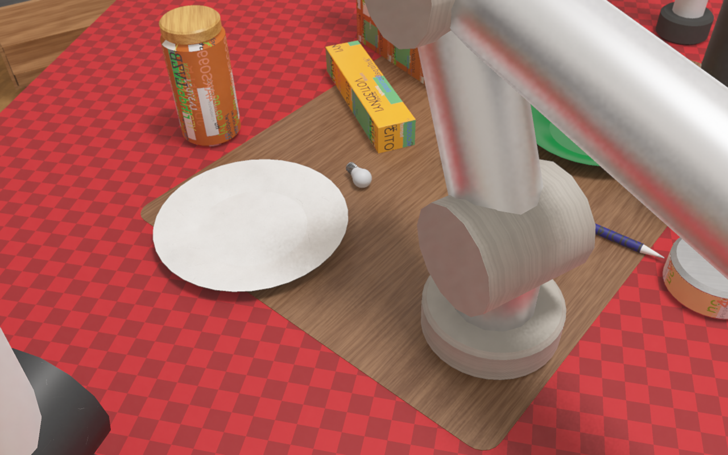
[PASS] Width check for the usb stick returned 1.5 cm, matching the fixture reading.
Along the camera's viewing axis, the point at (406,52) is 91.6 cm out.
